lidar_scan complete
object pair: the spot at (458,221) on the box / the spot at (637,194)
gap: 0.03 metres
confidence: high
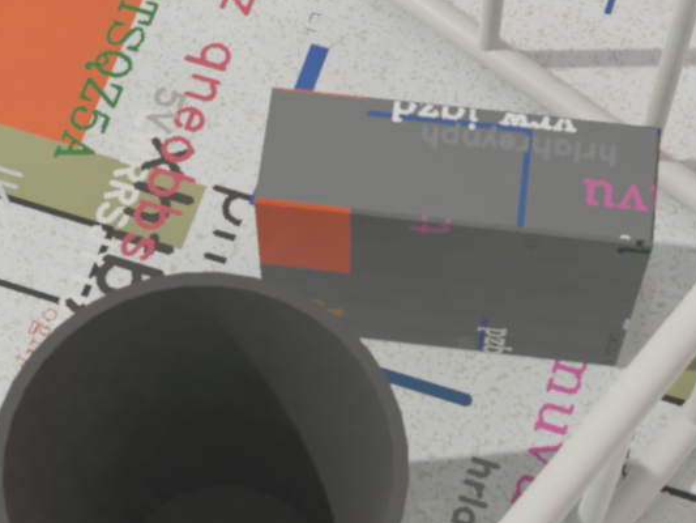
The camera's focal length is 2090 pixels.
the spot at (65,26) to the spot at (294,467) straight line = 0.11 metres
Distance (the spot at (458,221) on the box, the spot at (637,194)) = 0.03 metres
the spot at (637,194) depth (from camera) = 0.35 metres
